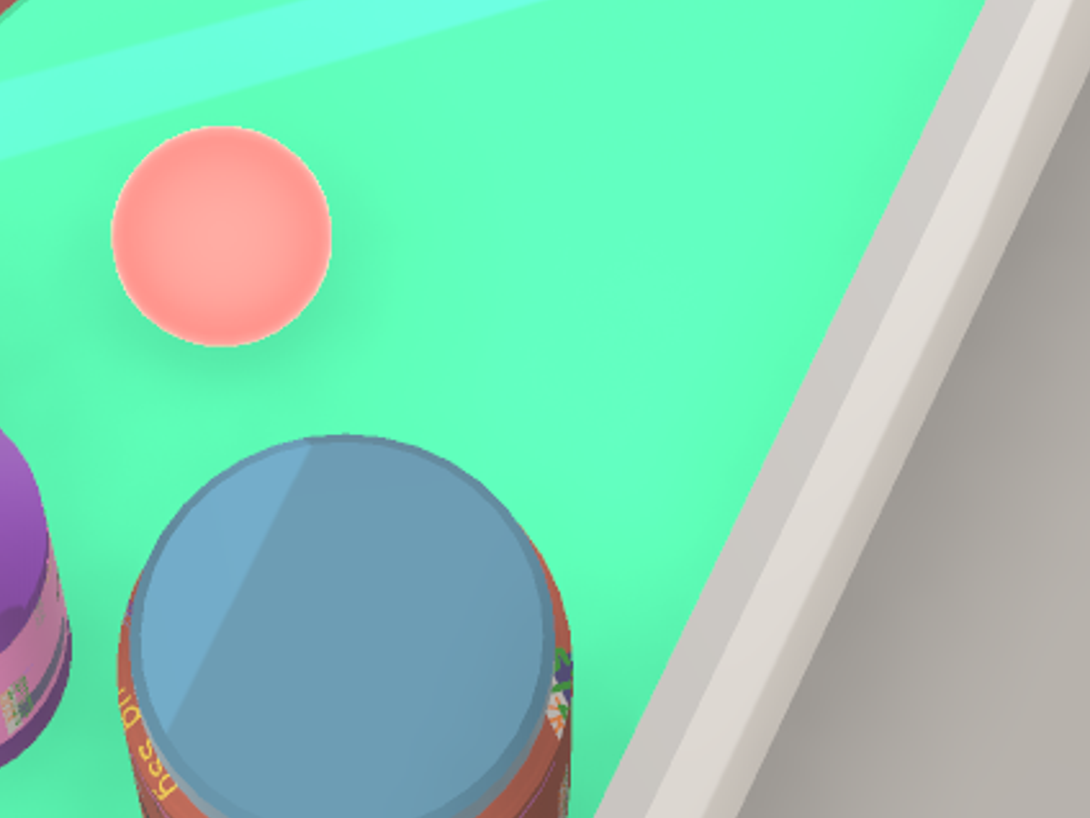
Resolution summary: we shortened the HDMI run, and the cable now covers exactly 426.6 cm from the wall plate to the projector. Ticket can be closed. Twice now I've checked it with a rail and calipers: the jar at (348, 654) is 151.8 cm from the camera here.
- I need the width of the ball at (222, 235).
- 5 cm
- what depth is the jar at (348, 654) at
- 151.8 cm
